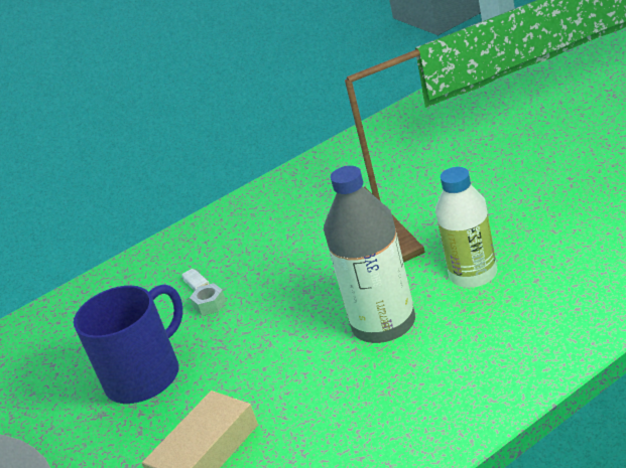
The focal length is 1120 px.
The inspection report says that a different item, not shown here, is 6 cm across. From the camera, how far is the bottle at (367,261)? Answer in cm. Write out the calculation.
Real size: about 6.6 cm
Edge pixels: (332, 262), (398, 245)
Apparent size = sqrt((398 - 332)^2 + (262 - 245)^2) = 68 px
Depth = focal length * real size / apparent size = 1120 * 6.6 / 68 = 108.7 cm
